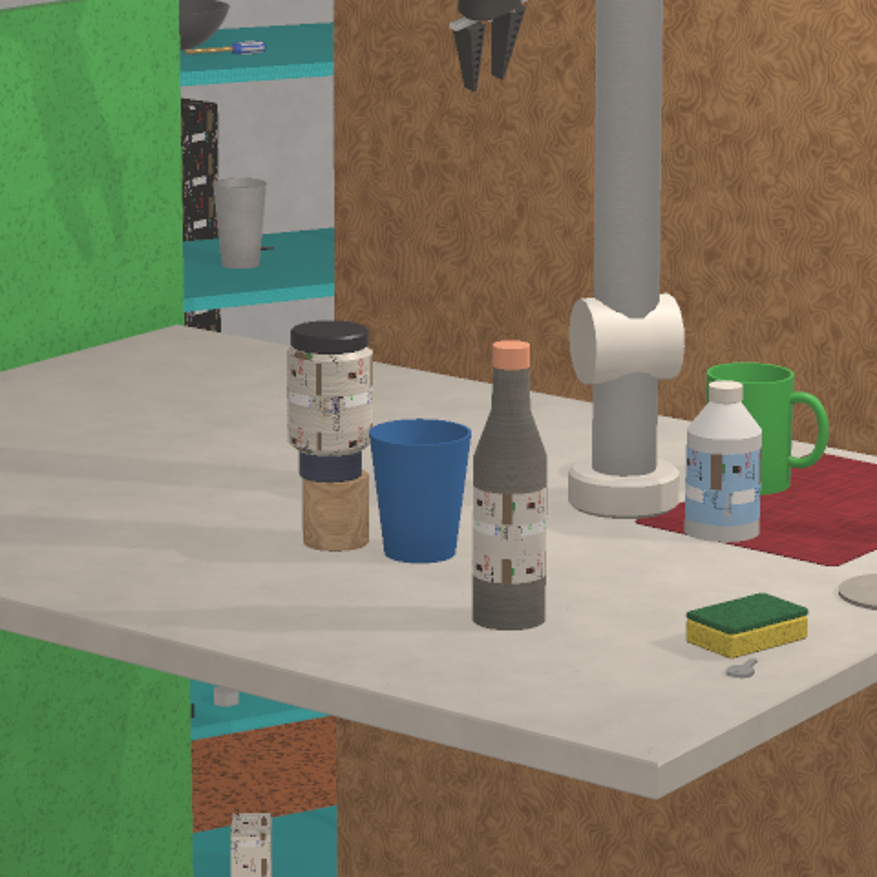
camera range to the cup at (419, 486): 2.84 m
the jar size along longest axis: 0.12 m
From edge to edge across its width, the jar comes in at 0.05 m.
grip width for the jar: 0.05 m
